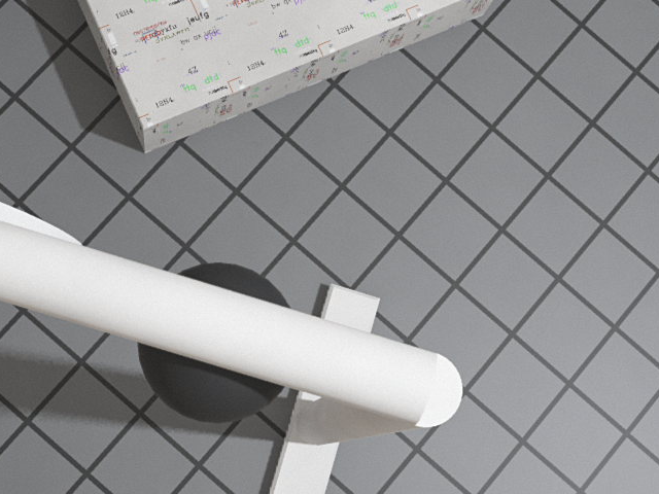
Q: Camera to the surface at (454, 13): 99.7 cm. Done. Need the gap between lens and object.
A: 99.7 cm.
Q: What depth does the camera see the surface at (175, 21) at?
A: About 93.7 cm.
